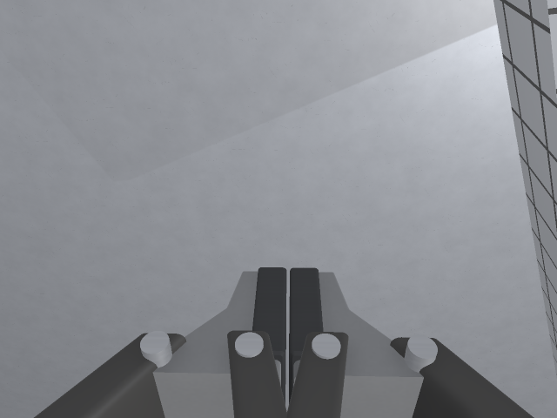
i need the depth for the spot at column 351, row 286 1352 millimeters.
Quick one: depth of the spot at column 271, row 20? 867 millimeters.
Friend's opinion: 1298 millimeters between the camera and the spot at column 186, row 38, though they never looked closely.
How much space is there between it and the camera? 900 millimeters.
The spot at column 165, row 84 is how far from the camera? 965 millimeters.
